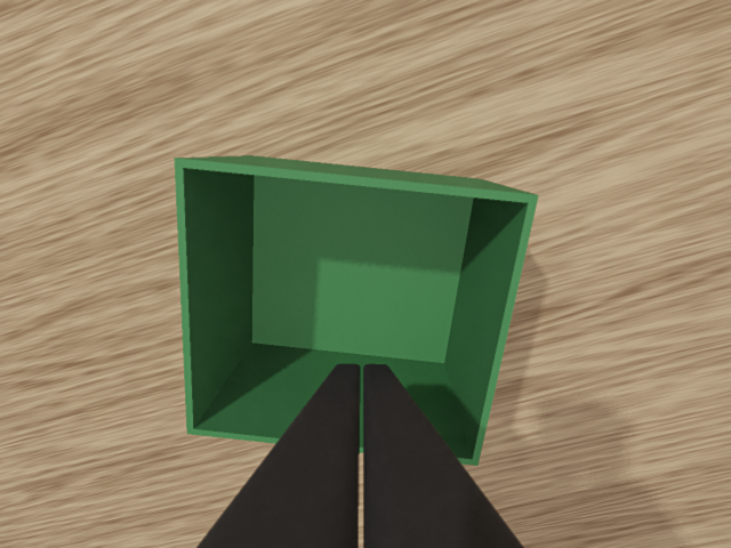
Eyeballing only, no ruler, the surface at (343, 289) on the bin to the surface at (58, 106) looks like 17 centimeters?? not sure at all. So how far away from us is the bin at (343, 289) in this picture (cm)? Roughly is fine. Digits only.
19
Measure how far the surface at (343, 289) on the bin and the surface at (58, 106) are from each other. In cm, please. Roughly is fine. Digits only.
15
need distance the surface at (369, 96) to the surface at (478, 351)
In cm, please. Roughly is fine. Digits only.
11
